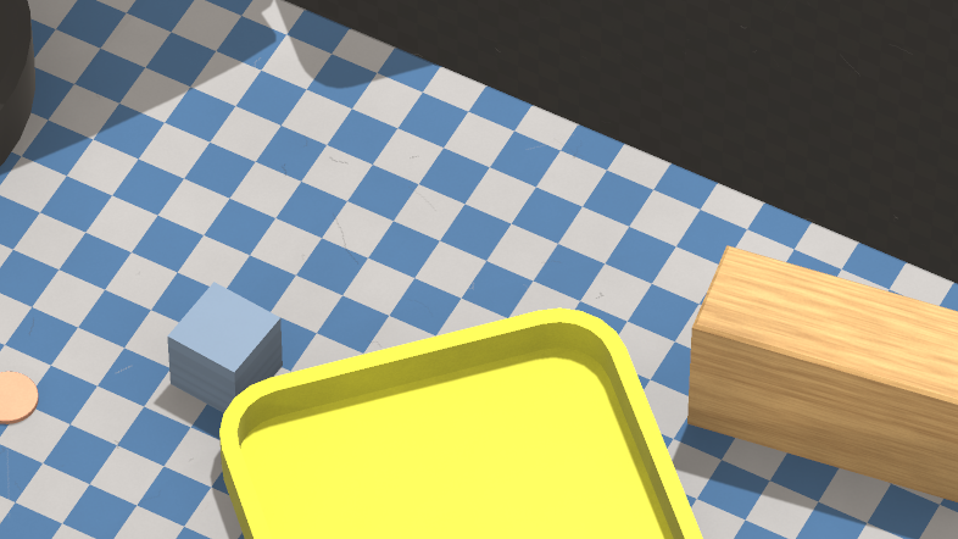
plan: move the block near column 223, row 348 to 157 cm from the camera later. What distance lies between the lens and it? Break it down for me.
Actual size: about 3.6 cm
Edge pixels: (177, 324), (271, 376)
Size in the image = sqrt((271 - 177)^2 + (376 - 324)^2) = 107 px
Focal length: about 6450 px
Distance from the camera = focal length * actual size / size in the image = 6450 * 3.6 / 107 = 217.0 cm
